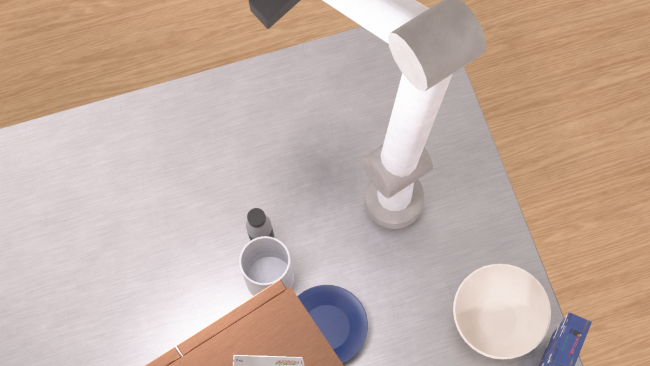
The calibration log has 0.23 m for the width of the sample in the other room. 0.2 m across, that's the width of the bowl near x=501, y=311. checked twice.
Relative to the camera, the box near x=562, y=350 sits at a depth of 1.97 m.
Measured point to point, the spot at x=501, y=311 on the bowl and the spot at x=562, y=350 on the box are 0.25 m apart.
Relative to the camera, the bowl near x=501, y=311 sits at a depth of 2.2 m.
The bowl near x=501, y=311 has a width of 0.2 m.
